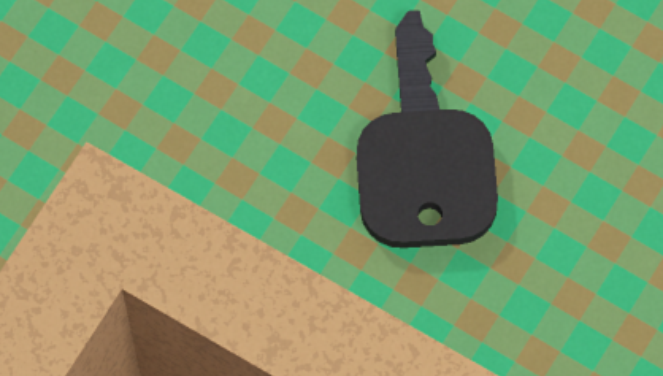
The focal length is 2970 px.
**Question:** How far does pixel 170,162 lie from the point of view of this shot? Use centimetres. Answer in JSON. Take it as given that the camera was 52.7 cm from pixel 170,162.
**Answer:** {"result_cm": 52.7}

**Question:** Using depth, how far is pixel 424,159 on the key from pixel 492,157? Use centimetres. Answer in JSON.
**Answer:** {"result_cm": 1.2}

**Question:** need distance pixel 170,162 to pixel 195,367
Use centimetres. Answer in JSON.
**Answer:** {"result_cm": 25}

